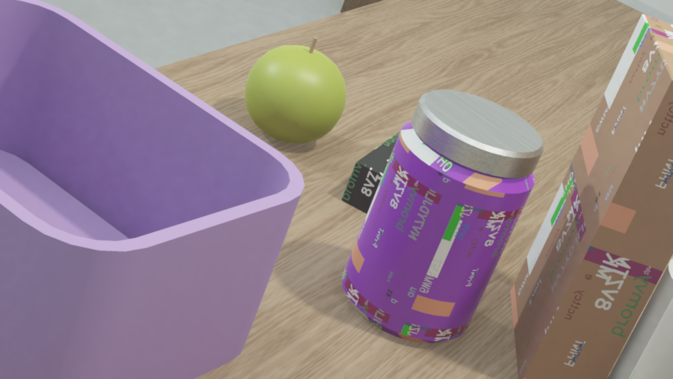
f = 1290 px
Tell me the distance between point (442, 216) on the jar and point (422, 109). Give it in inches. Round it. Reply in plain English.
The vector from point (442, 216) on the jar to point (422, 109) has a length of 2 in.
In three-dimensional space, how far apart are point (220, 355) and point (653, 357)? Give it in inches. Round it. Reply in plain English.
Going straight from point (220, 355) to point (653, 357) covers 7 in.
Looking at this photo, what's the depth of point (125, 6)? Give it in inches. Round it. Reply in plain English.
Along the camera's viewing axis, point (125, 6) is 123 in out.
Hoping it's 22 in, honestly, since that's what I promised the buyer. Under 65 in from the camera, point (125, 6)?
No.
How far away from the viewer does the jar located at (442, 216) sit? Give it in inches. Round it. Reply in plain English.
The jar located at (442, 216) is at a depth of 24 in.
